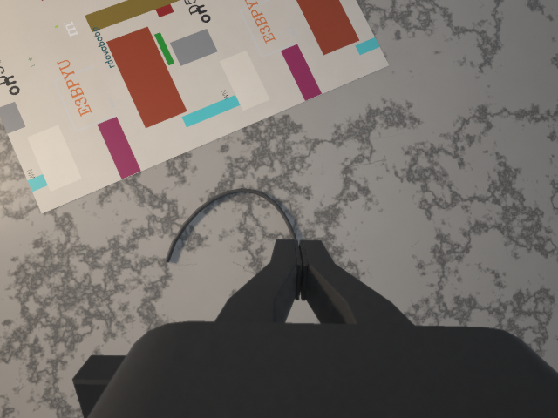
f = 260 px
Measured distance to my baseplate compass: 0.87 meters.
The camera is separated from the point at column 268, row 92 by 0.214 meters.
